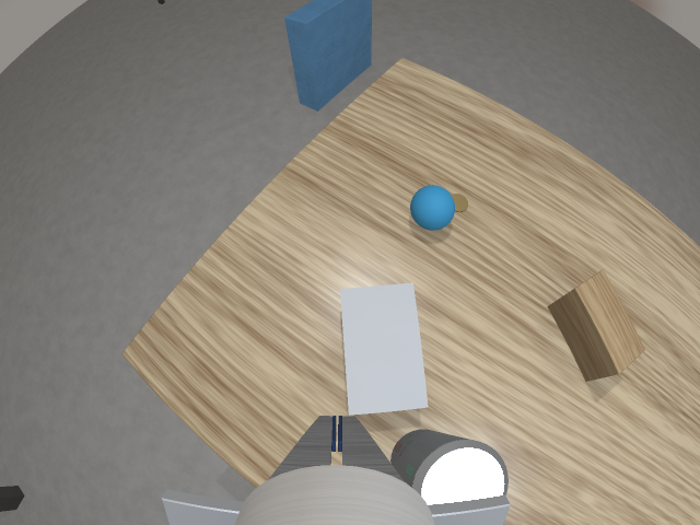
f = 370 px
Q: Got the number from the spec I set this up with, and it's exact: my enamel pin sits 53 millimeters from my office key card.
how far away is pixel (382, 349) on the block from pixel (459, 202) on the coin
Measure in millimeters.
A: 185 millimeters
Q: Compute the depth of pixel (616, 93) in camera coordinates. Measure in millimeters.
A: 1675 millimeters
